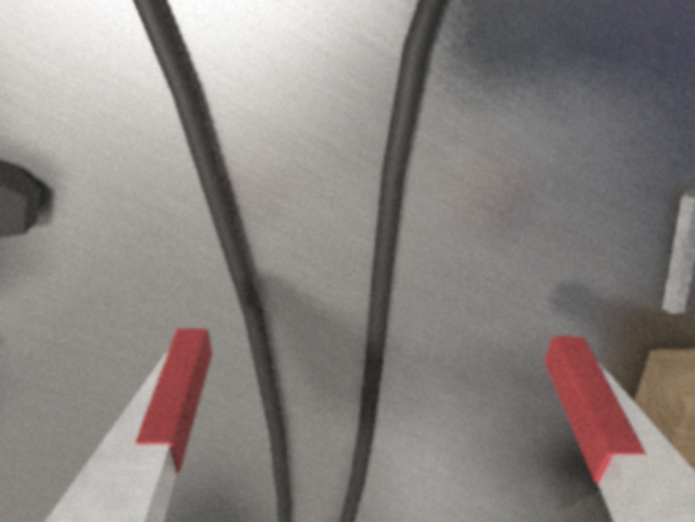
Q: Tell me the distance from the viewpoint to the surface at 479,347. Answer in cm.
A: 15.9
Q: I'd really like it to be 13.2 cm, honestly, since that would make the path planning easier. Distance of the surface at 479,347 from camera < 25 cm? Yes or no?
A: Yes
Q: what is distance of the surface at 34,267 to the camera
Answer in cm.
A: 14.7
